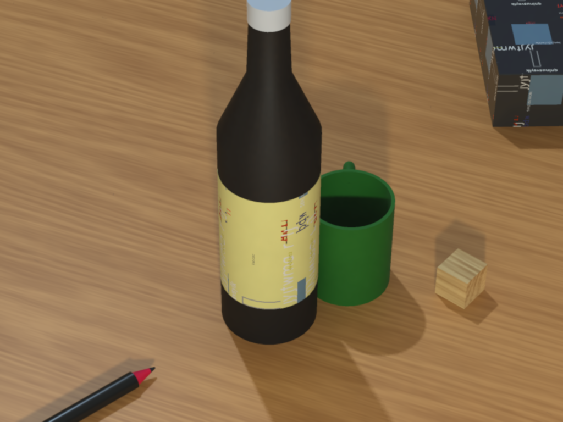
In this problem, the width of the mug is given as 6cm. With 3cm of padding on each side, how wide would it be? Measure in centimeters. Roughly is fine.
12cm.
